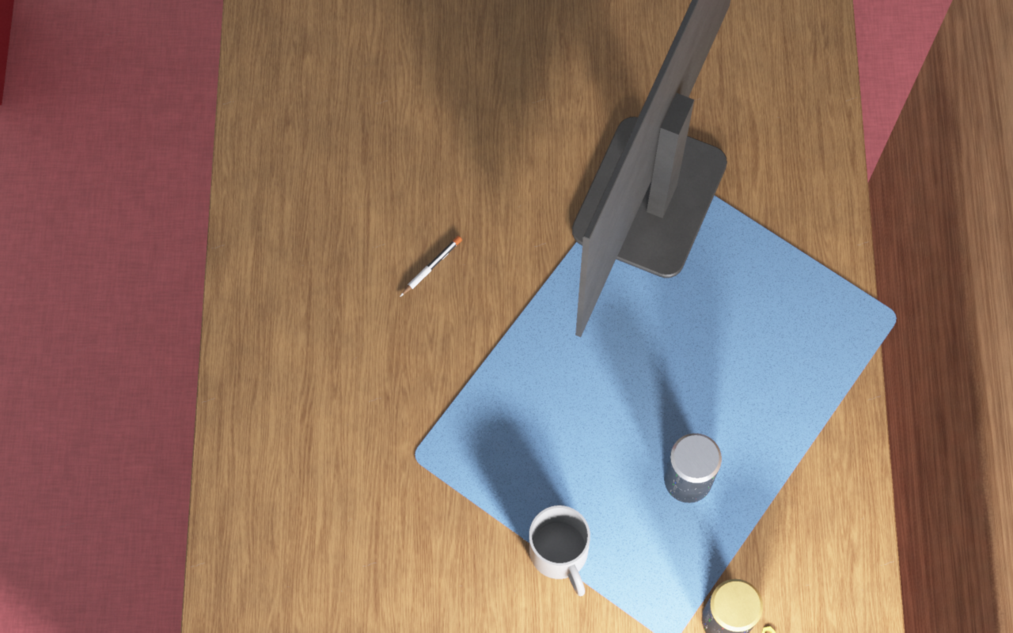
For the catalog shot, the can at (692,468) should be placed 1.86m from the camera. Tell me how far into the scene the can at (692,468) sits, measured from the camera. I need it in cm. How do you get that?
True size ≈ 6.3 cm
Edge pixels: (669, 460), (715, 475)
Size in pixels = √((715 − 669)² + (475 − 460)²) = 48 px
Focal length ≈ 1650 px
Depth = focal length × true size / size in pixels = 1650 × 6.3 / 48 = 216.6 cm
